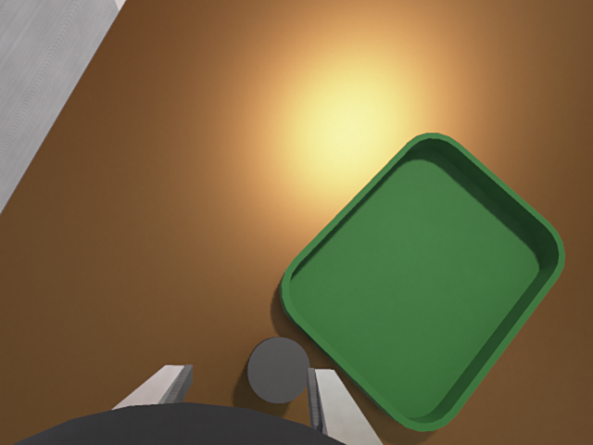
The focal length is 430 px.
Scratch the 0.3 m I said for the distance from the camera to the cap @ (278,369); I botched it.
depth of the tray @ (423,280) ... 0.283 m
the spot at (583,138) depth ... 0.327 m
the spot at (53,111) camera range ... 0.806 m
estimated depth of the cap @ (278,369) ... 0.233 m
